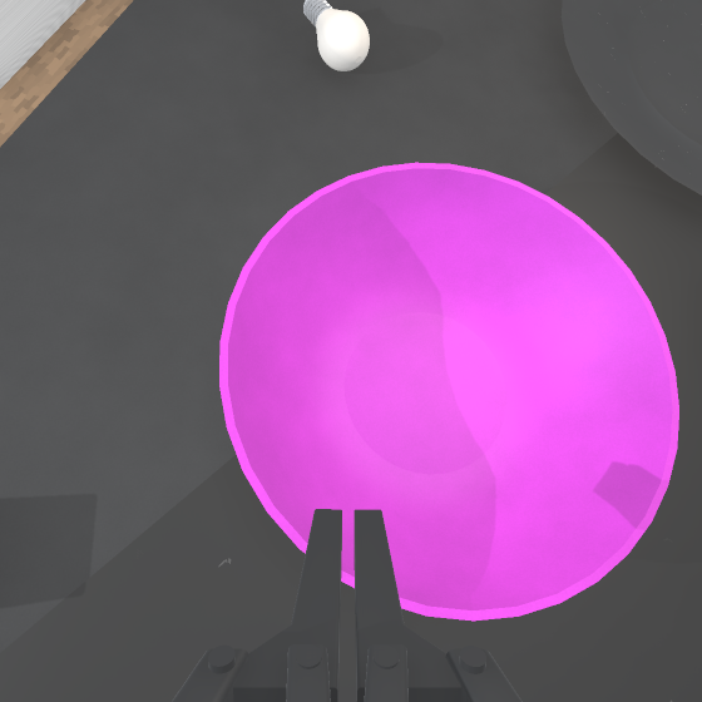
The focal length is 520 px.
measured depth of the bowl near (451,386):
24.3 centimetres.
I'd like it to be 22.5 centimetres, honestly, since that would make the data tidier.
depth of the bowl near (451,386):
24.3 centimetres.
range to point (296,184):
27.3 centimetres.
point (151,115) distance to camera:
27.4 centimetres.
